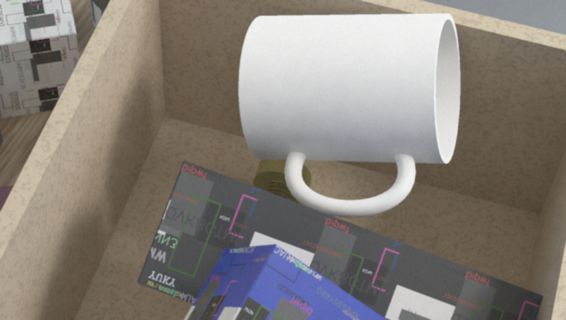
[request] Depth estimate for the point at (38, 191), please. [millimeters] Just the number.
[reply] 663
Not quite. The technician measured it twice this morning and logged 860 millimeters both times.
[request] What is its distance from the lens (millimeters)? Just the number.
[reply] 860
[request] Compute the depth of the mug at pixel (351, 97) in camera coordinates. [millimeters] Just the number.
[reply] 892
